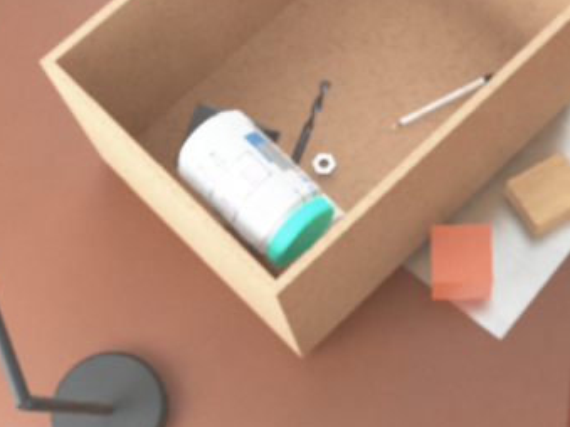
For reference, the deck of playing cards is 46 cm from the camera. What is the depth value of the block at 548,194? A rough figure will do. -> roughly 118 cm
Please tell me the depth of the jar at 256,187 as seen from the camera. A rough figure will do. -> roughly 101 cm
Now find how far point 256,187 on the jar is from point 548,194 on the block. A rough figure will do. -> roughly 33 cm
